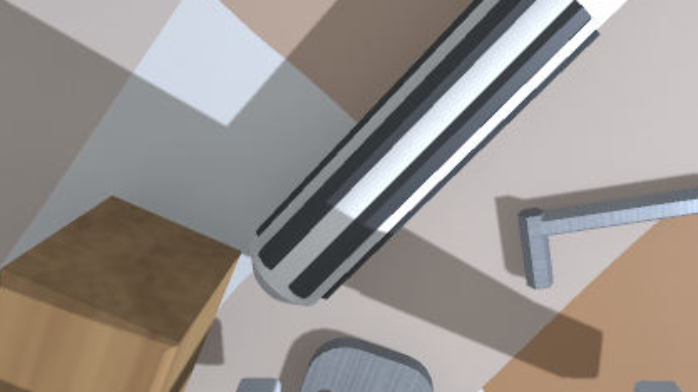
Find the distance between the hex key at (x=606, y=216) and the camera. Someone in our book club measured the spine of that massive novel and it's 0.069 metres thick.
0.101 metres
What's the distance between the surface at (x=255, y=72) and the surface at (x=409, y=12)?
0.028 metres
